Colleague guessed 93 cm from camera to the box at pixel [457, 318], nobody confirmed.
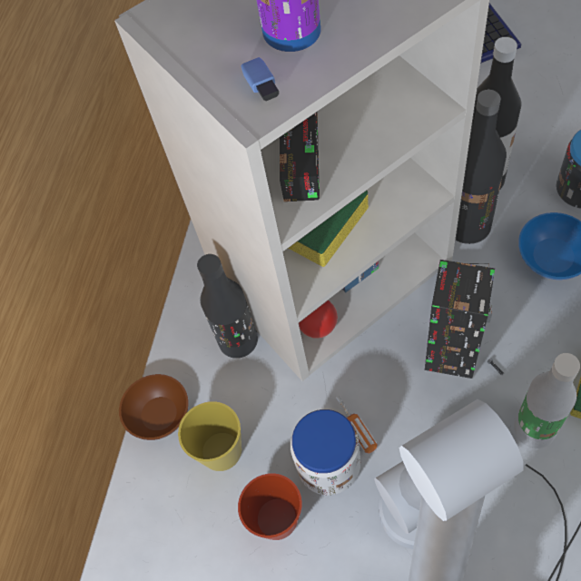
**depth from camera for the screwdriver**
around 113.9 cm

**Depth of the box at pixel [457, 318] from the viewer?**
around 103.2 cm

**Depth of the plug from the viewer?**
around 73.7 cm

